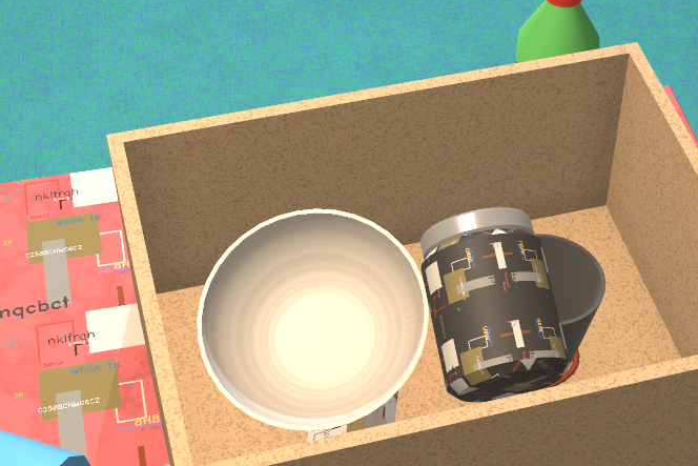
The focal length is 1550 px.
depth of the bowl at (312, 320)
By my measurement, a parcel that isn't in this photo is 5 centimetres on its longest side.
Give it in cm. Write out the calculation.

True size ~ 15.4 cm
Opposite edges: (231, 401), (394, 238)
Size in the image = sqrt((394 - 231)**2 + (401 - 238)**2) = 231 px
Depth = focal length * true size / size in the image = 1550 * 15.4 / 231 = 103.3 cm
